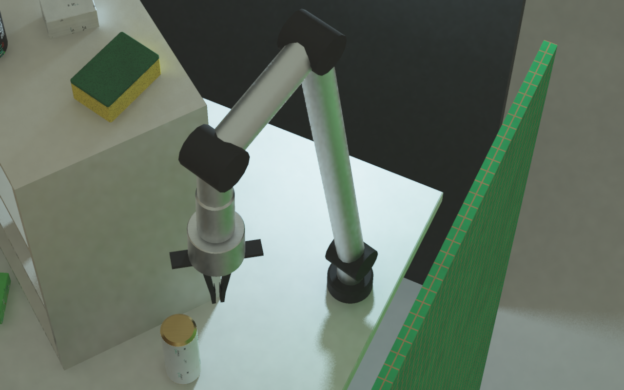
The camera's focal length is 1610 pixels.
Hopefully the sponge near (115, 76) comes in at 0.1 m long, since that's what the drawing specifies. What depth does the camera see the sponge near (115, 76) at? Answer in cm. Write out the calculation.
True size ~ 10.9 cm
Edges: (85, 106), (146, 46)
Size in the image = sqrt((146 - 85)**2 + (106 - 46)**2) = 86 px
Depth = focal length * true size / size in the image = 1610 * 10.9 / 86 = 204.1 cm
